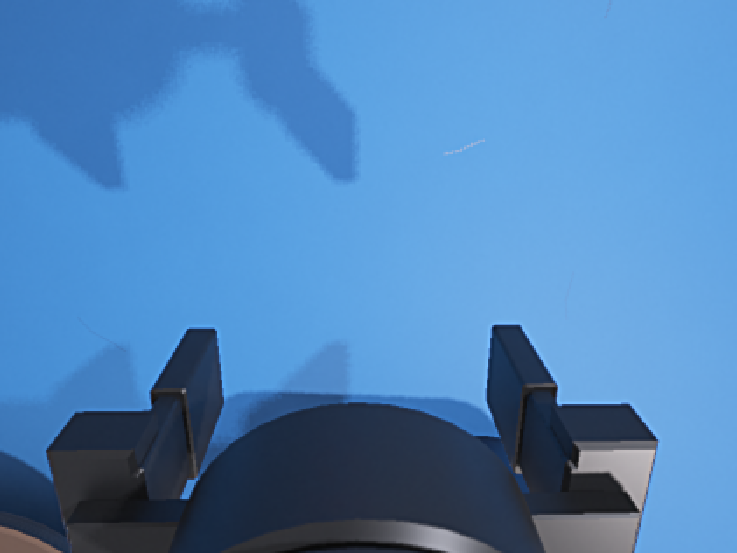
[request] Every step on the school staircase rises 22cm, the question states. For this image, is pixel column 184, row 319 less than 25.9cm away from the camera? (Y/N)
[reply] Y.
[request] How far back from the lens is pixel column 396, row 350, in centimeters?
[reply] 22.6
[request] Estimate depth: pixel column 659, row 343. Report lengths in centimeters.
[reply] 23.2
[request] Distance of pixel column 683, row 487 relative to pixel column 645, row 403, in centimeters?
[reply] 5.4
